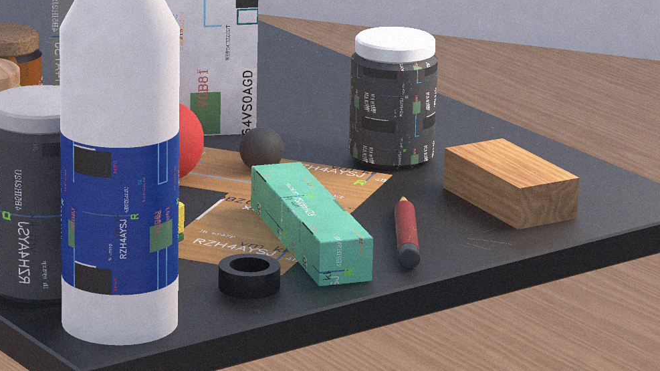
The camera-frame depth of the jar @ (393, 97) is 2.18 m.
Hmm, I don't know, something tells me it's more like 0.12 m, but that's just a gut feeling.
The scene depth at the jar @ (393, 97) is 2.18 m.
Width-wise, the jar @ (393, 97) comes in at 0.08 m.
